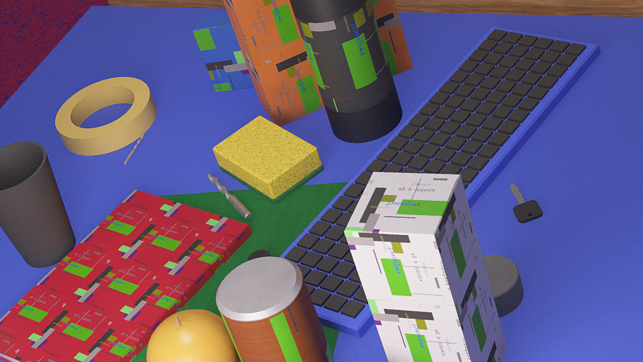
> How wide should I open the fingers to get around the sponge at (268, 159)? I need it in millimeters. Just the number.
72
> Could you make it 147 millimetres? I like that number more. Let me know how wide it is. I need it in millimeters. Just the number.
72
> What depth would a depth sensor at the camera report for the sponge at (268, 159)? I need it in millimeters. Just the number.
1435
